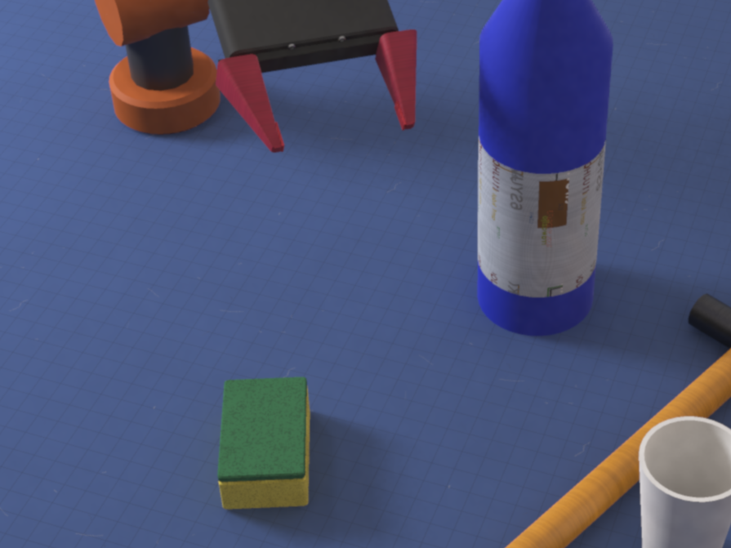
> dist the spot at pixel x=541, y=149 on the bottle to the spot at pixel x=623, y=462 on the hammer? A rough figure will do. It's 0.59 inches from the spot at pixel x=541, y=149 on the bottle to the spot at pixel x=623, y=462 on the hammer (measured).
Roughly 8 inches. The 0.59 inches figure must have the wrong number or unit.
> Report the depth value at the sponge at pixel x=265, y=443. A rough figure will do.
41 inches.
